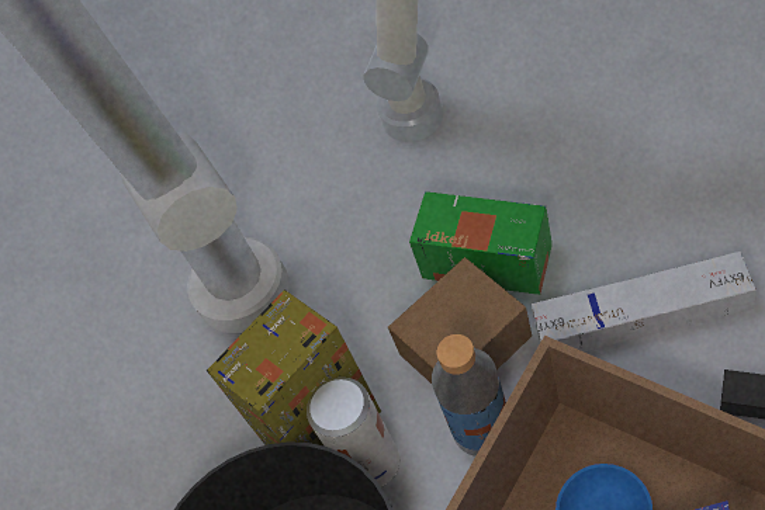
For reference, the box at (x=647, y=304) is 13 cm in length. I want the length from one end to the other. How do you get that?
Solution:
Physical size = 13.0 cm (given)
There's nothing to calculate: the length is 13.0 cm.
